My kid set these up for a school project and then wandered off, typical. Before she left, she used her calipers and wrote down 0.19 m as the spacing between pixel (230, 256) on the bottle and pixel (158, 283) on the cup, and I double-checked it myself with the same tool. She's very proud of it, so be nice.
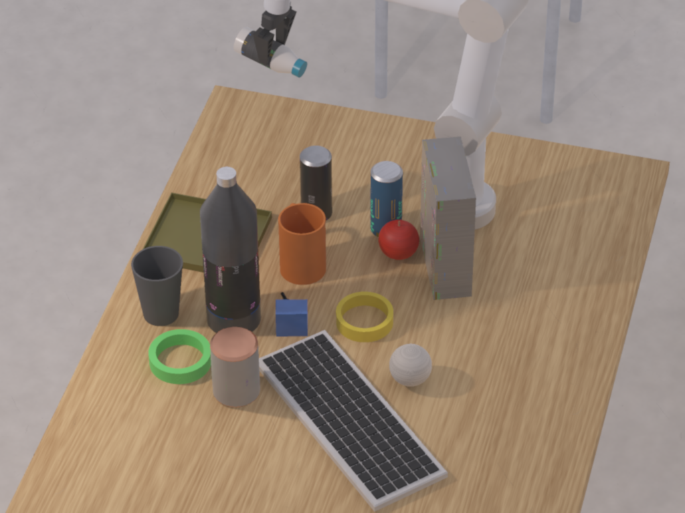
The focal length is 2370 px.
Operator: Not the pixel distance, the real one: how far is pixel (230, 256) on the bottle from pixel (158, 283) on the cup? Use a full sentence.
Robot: From pixel (230, 256) on the bottle to pixel (158, 283) on the cup it is 0.19 m.
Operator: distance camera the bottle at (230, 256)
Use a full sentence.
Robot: The bottle at (230, 256) sits 5.09 m from the camera.
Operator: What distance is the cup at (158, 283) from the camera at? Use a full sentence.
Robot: The cup at (158, 283) has a depth from the camera of 5.17 m.
